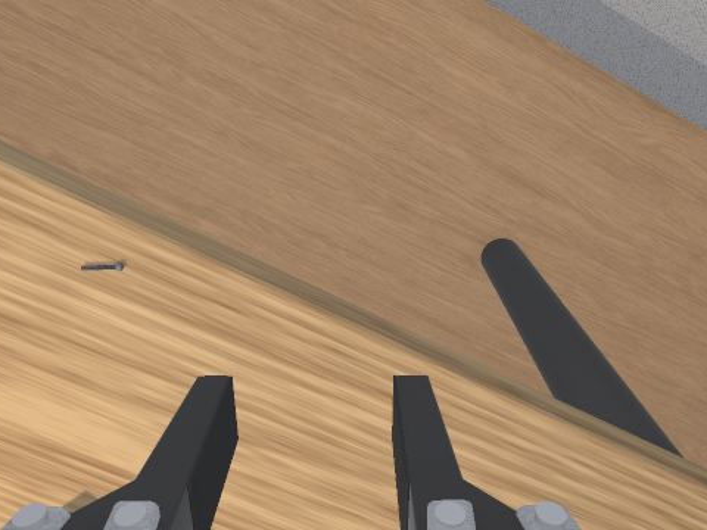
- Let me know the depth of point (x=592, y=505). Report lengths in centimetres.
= 39.1
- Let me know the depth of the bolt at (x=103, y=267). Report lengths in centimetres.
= 32.7
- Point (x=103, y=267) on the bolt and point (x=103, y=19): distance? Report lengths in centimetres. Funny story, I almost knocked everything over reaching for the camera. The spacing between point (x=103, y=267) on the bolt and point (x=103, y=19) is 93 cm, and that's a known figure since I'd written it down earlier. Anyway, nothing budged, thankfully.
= 93
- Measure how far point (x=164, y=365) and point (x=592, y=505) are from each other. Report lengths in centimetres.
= 32.3
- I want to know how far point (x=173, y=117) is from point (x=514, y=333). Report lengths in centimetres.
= 91.1
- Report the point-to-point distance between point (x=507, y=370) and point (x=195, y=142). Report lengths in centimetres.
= 90.3
